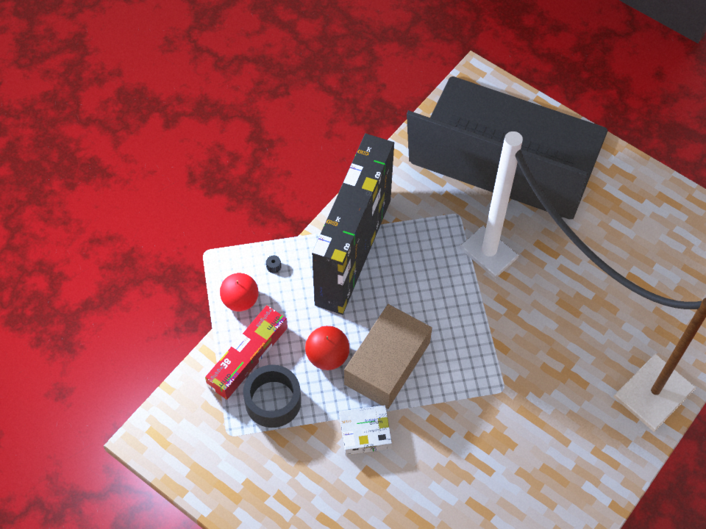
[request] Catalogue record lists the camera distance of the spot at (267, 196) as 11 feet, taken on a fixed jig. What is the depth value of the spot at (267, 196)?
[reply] 11 feet.
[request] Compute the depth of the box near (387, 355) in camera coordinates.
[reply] About 7.5 feet.
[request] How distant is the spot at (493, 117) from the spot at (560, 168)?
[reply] About 1.2 feet.
